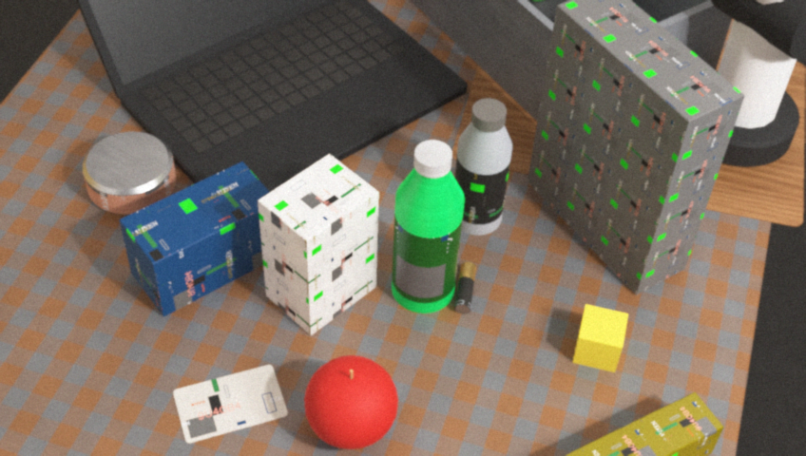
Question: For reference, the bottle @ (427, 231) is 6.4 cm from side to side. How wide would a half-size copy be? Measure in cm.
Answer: 3.2 cm

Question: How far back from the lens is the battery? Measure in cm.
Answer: 121.2 cm

